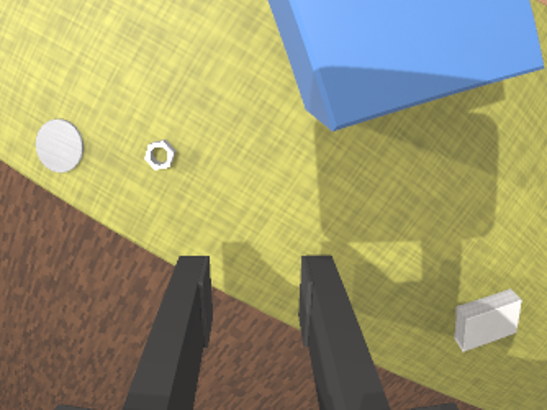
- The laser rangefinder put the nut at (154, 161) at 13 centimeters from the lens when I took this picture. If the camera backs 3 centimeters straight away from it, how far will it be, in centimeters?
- 16 centimeters
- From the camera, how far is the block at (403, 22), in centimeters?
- 8 centimeters
